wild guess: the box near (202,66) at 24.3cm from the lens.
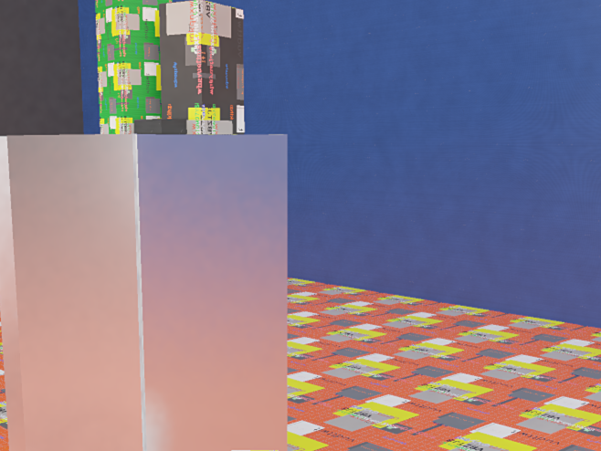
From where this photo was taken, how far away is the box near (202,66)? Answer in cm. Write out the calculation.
True size ≈ 15.3 cm
Endpoints: (201, 0), (201, 133)
Size in the image = 133 - 0 = 133 px
Focal length ≈ 870 px
Distance from the camera = focal length * true size / size in the image = 870 * 15.3 / 133 = 100.1 cm
